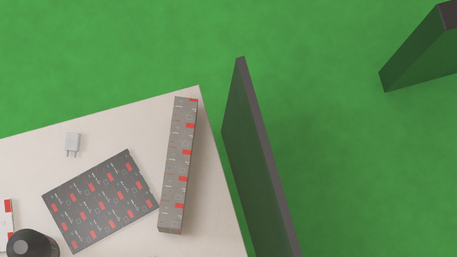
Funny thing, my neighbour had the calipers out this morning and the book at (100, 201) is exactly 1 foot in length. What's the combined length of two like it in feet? 2 feet
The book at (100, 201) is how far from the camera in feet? 10.3 feet
